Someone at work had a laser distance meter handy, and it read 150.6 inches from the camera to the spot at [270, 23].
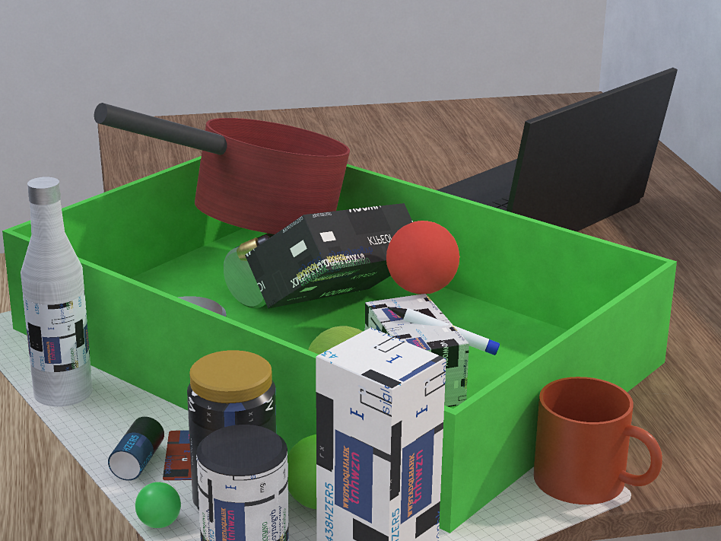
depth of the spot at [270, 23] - 150.6 inches.
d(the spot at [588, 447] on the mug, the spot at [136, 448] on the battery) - 16.1 inches.
